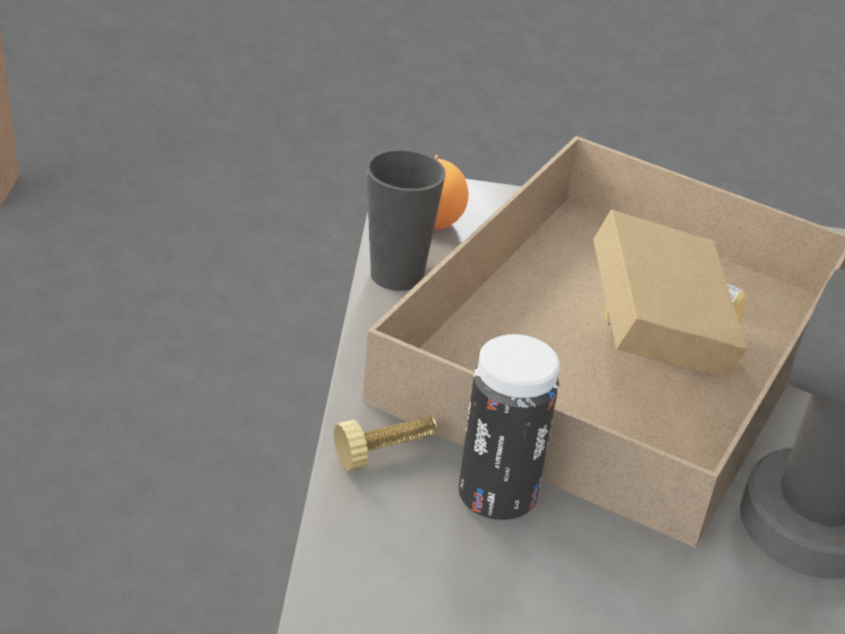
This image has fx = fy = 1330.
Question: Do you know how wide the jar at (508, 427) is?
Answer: 60 millimeters

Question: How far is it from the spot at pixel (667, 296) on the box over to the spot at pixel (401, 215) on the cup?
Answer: 249 millimeters

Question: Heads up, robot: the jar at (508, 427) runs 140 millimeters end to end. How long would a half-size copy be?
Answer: 70 millimeters

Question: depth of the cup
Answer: 1135 millimeters

